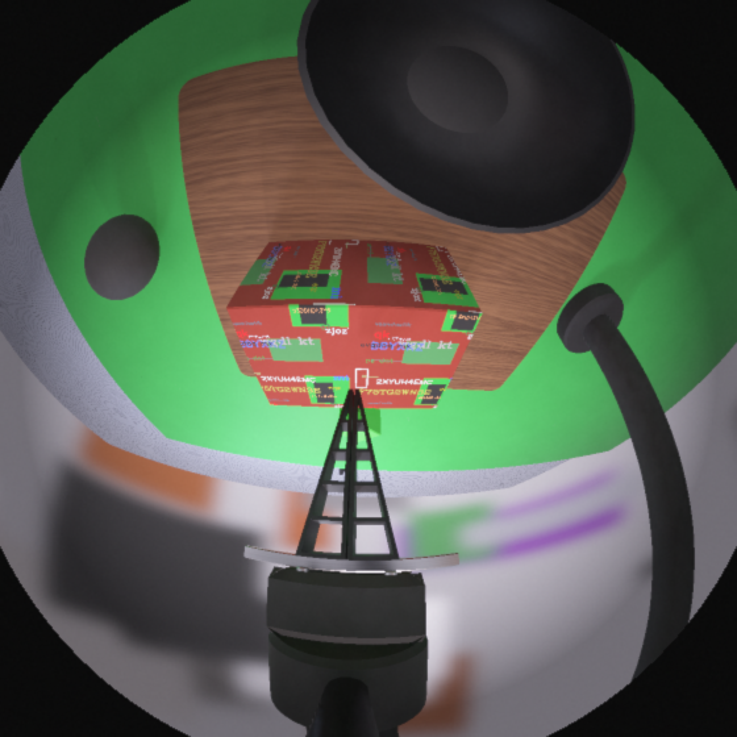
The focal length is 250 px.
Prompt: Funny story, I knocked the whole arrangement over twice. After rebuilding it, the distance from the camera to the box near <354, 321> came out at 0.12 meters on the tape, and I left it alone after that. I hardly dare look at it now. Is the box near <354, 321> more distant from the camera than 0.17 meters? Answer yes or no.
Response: No

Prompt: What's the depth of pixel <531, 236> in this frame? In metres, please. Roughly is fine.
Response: The depth is 0.15 meters.

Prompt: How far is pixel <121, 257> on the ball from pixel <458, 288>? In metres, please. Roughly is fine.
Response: It comes to 0.21 meters.

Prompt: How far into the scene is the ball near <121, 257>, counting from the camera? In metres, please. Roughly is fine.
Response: The camera is 0.1 meters from the ball near <121, 257>.

